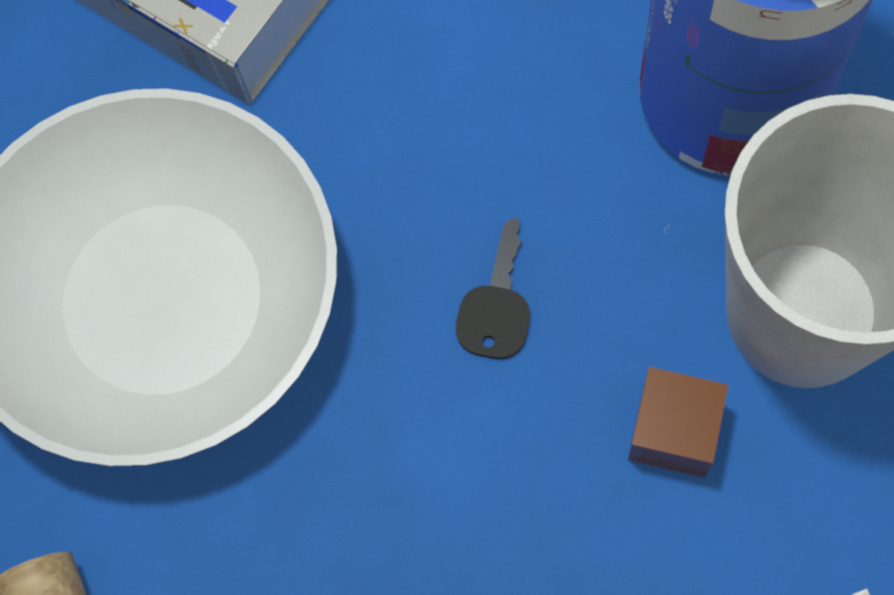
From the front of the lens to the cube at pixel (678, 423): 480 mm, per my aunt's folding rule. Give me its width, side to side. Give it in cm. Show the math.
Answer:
Distance from the camera = 48.0 cm (from the question)
Opposite edges: (638, 413), (719, 431)
Span in the image = sqrt((719 - 638)**2 + (431 - 413)**2) = 83 px
Focal length ~ 1610 px
Actual span = distance from the camera * span in the image / focal length = 48.0 * 83 / 1610 = 2.5 cm
